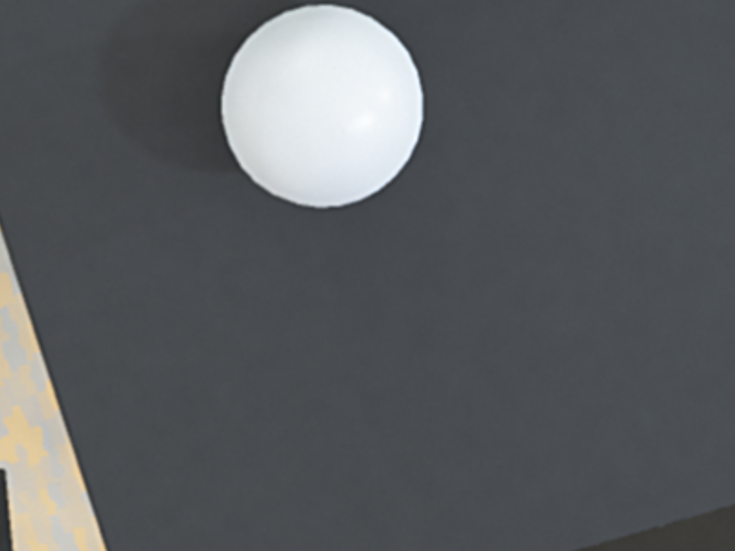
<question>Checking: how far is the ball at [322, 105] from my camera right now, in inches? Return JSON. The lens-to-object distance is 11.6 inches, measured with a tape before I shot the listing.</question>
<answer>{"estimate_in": 11.6}</answer>
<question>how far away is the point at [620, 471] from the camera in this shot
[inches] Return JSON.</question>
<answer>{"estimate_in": 16.8}</answer>
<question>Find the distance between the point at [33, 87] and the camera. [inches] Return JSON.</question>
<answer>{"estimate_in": 13}</answer>
